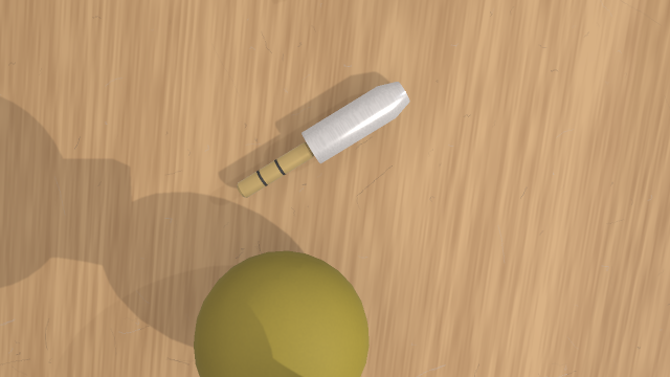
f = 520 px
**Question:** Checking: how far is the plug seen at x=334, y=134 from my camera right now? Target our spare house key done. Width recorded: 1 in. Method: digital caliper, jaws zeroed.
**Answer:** about 7.1 in

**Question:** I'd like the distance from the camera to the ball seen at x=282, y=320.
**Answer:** about 5.8 in

